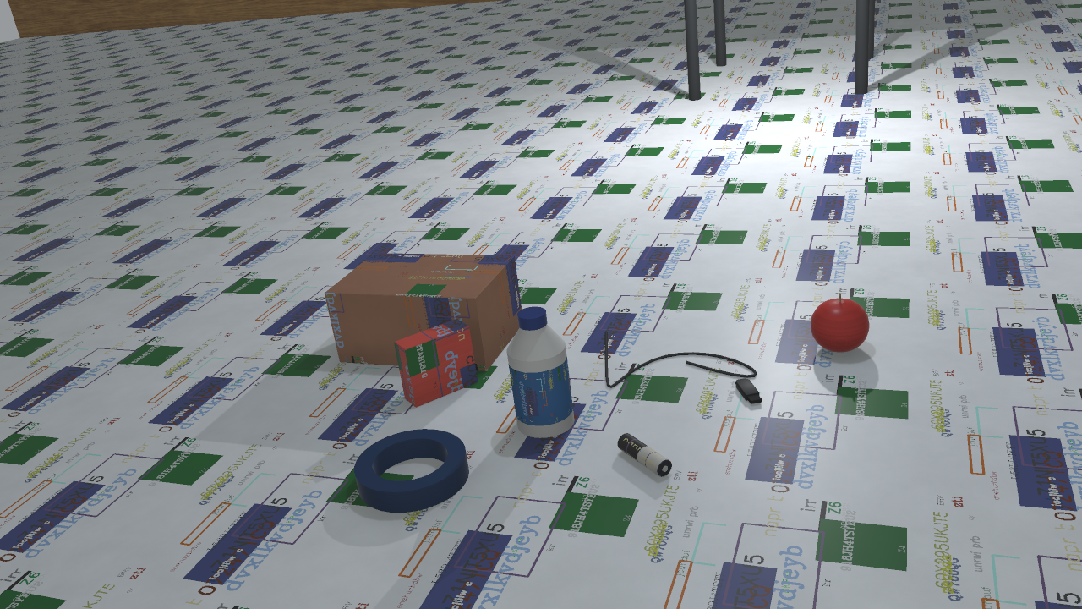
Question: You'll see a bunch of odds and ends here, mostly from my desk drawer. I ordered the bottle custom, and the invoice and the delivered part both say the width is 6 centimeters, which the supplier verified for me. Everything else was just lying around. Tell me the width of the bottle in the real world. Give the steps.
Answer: True span = 6.0 cm (given)
So the width is 6.0 cm.
